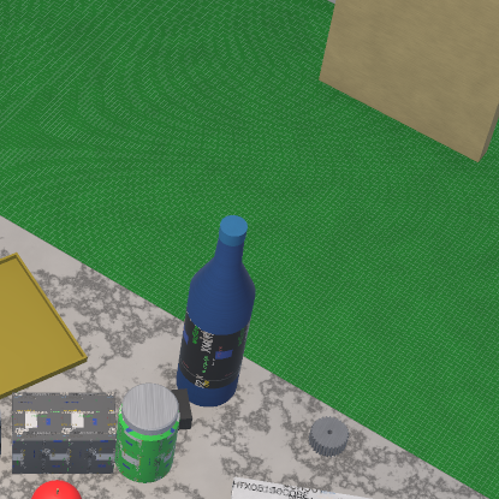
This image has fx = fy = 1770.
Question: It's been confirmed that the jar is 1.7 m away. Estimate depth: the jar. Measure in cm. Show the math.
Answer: Distance from the camera = 170.0 cm (from the question)
There's nothing to calculate: the depth is 170.0 cm.
